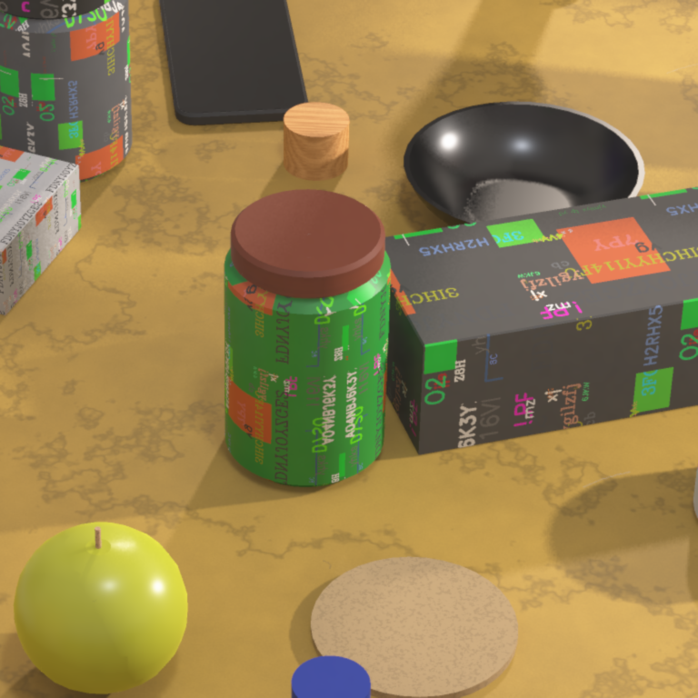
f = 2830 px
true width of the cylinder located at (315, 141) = 4 cm
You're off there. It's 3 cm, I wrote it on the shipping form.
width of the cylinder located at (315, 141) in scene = 3 cm
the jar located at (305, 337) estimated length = 12 cm
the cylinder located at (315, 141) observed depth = 131 cm
